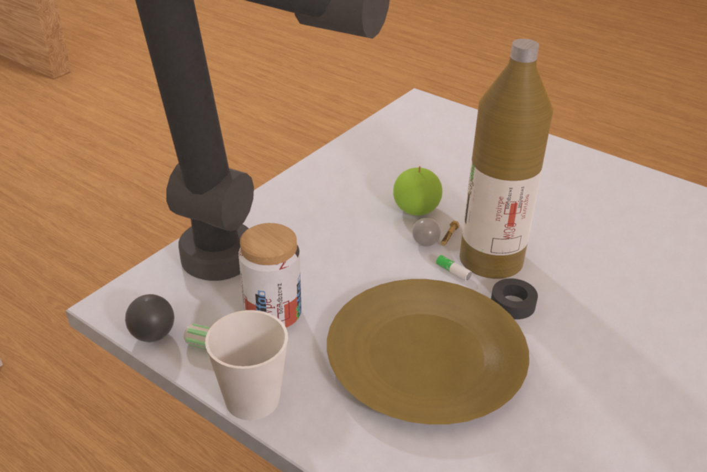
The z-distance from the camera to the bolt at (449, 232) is 42.8 inches.
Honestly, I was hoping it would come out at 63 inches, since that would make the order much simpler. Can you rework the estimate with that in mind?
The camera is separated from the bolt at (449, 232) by 42.8 inches.
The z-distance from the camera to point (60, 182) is 95.4 inches.
